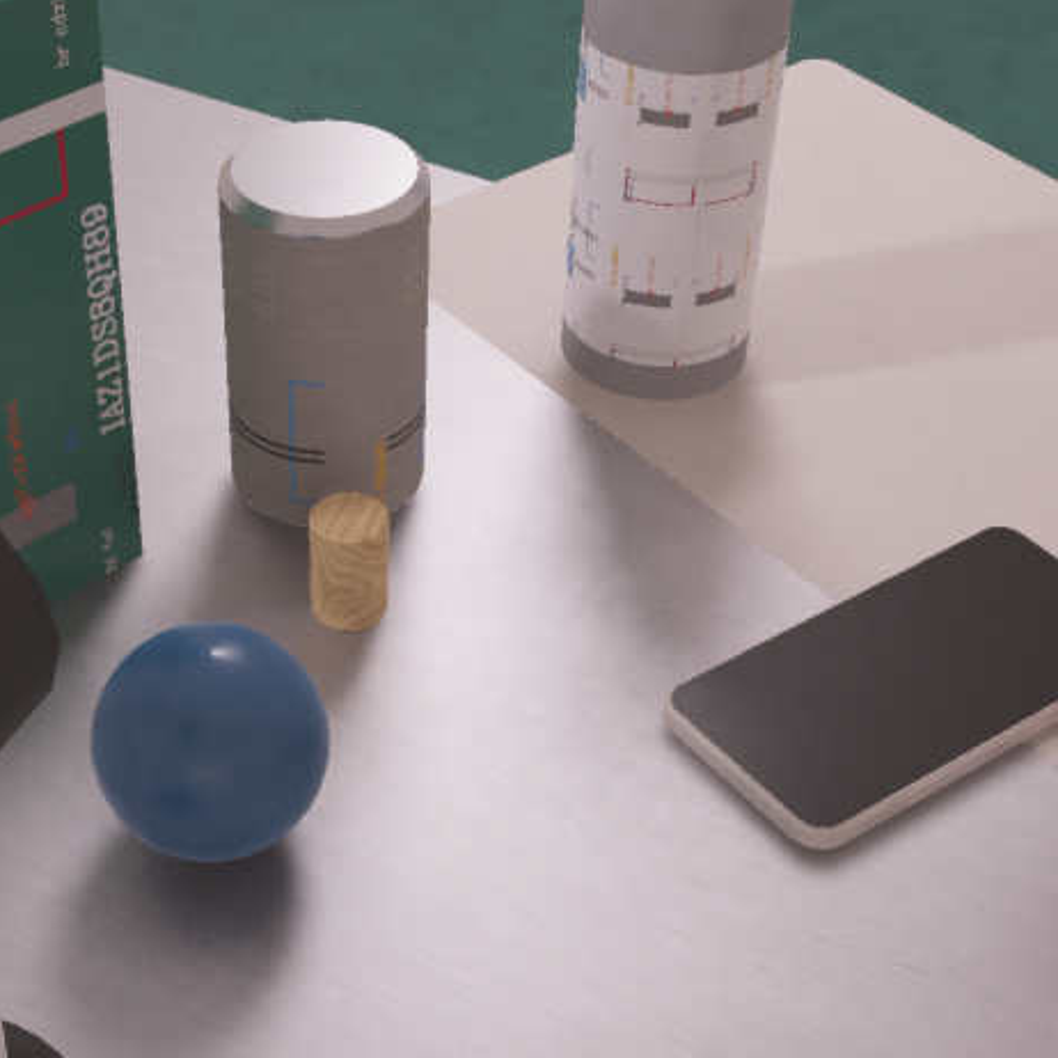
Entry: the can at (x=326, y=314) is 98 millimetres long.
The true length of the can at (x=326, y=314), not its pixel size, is 98 millimetres.
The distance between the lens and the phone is 542 millimetres.
